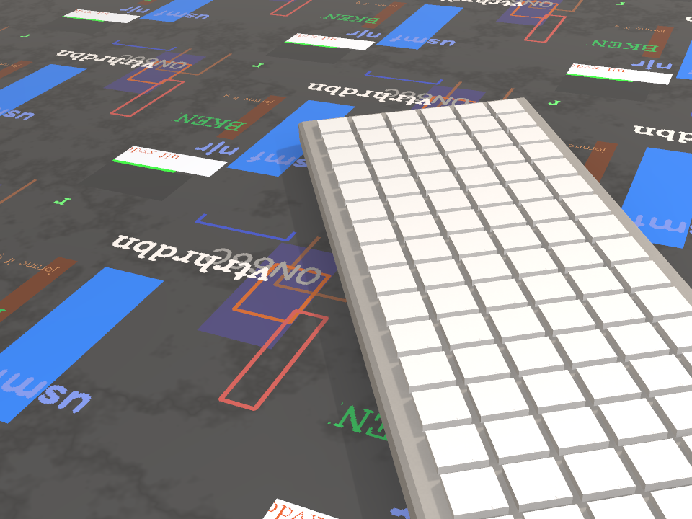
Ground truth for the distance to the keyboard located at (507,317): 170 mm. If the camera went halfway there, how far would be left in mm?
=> 85 mm
